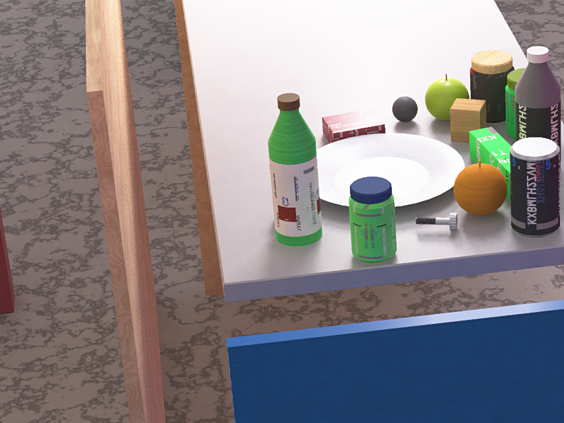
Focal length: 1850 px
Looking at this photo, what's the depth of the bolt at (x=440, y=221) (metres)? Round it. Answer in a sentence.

Along the camera's viewing axis, the bolt at (x=440, y=221) is 2.5 m out.

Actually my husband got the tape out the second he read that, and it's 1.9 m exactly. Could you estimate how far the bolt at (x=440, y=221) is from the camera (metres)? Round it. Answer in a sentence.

Relative to the camera, the bolt at (x=440, y=221) sits at a depth of 1.9 m.

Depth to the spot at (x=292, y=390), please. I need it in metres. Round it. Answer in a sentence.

The spot at (x=292, y=390) sits 1.6 m from the camera.

